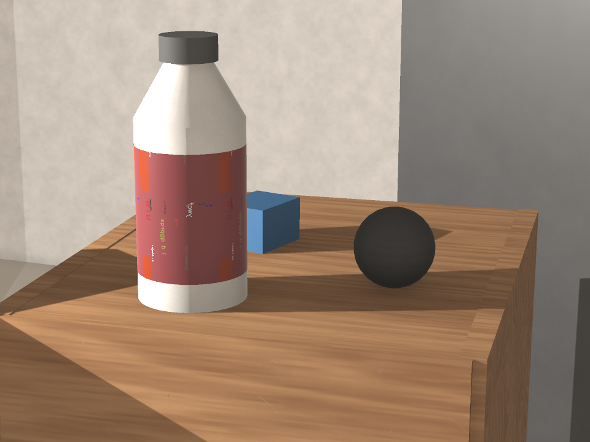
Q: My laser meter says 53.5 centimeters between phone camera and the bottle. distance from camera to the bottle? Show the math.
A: Distance from the camera = 53.5 cm (given)
So the depth is 53.5 cm.
